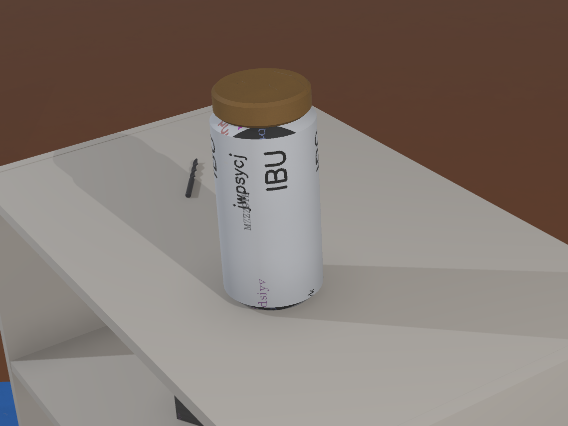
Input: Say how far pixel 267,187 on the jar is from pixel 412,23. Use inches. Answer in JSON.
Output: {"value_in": 153.3}
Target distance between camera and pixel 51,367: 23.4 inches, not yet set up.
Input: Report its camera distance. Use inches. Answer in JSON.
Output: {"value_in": 38.6}
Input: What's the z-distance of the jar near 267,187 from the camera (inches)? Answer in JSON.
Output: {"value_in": 26.8}
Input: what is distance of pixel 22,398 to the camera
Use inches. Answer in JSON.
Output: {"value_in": 39.9}
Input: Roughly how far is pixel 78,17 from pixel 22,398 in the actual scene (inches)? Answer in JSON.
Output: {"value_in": 153.1}
